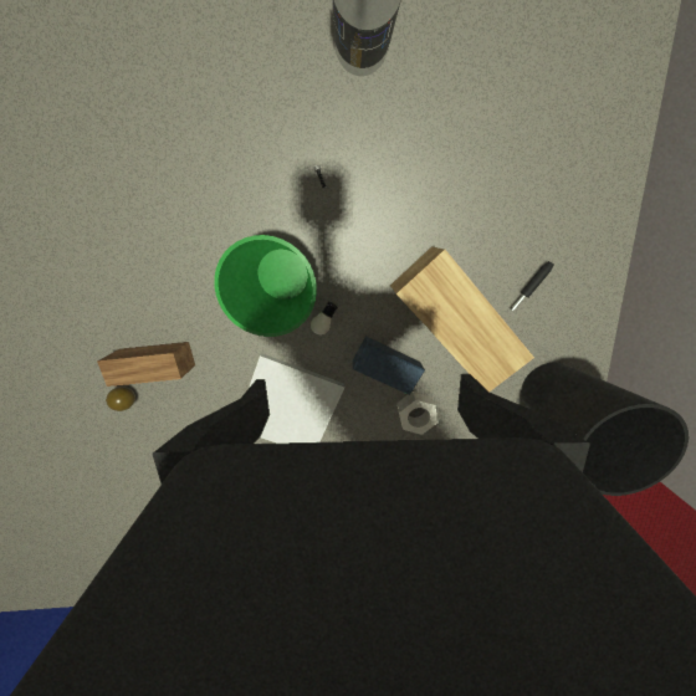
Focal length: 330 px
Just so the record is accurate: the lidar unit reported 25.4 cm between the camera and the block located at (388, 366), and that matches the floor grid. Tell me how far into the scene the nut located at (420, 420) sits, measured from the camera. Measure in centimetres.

28.5 cm from the camera.

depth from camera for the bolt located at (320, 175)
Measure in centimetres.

22.3 cm from the camera.

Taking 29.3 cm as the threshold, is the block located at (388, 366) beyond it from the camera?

No.

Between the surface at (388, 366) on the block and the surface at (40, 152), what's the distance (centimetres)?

Straight line: 27.5 cm.

